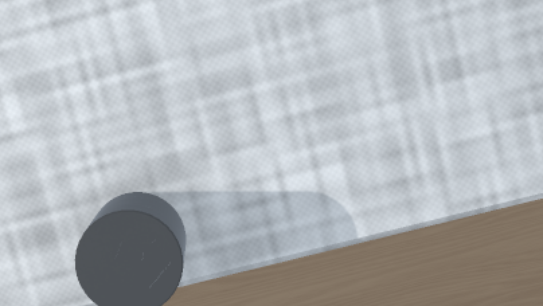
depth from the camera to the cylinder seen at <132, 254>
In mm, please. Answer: roughly 213 mm
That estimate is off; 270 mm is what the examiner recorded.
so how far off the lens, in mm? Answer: 270 mm
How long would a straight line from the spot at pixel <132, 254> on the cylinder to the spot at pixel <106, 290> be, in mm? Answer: roughly 15 mm
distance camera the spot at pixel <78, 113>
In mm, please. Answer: roughly 301 mm
